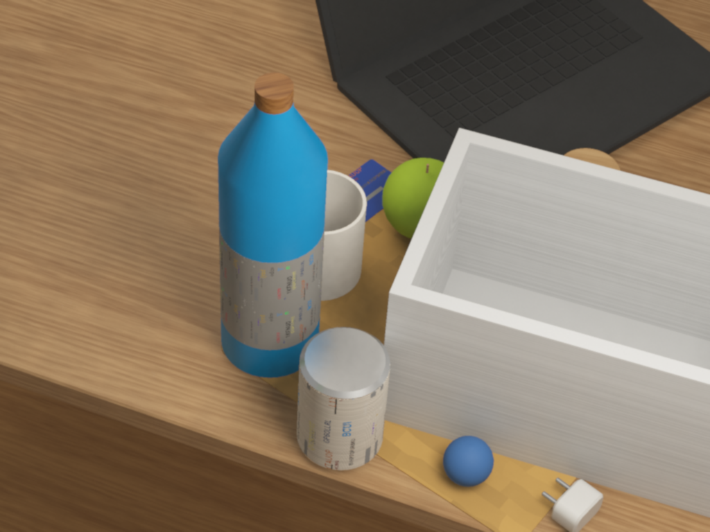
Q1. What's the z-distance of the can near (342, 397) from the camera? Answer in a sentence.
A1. The can near (342, 397) is at a depth of 1.37m.

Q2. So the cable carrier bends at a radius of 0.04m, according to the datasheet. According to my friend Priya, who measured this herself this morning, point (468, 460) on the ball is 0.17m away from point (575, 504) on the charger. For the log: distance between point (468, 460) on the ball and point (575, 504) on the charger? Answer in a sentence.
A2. Taking depth into account, point (468, 460) on the ball and point (575, 504) on the charger are 0.17m apart.

